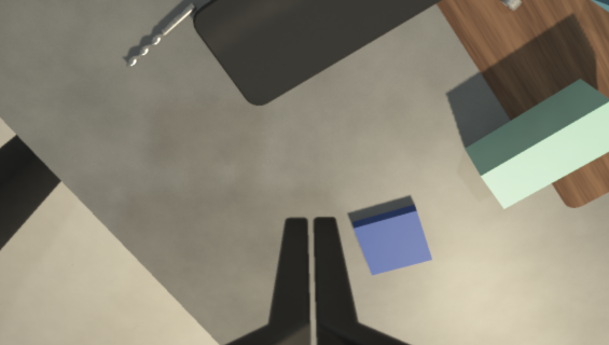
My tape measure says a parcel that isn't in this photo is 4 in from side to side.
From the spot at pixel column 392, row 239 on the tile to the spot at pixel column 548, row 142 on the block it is 5 in.
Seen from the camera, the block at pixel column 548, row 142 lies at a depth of 12 in.
